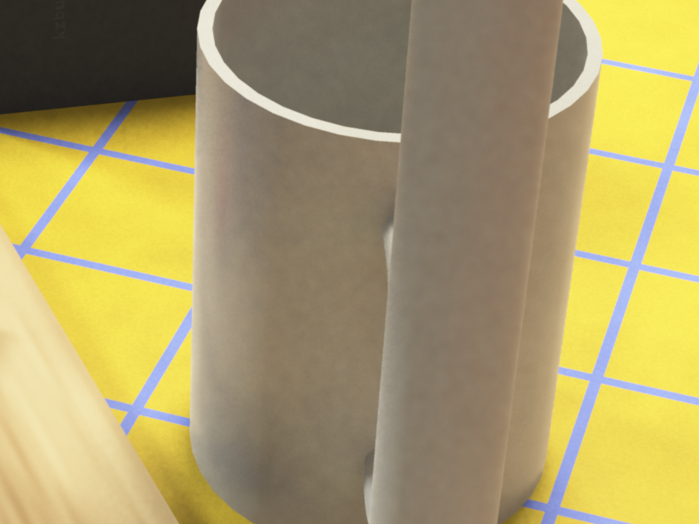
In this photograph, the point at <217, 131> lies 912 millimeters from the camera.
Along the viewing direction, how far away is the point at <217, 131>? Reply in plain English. 912 millimeters from the camera.
